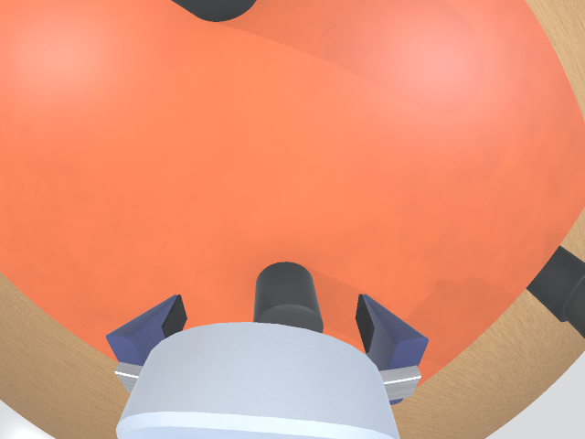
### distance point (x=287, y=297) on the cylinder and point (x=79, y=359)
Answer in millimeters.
About 1806 mm.

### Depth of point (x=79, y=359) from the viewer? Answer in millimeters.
About 1171 mm.

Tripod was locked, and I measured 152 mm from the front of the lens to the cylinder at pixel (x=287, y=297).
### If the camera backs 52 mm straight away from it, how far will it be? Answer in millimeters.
204 mm.

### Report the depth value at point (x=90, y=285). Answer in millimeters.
About 188 mm.

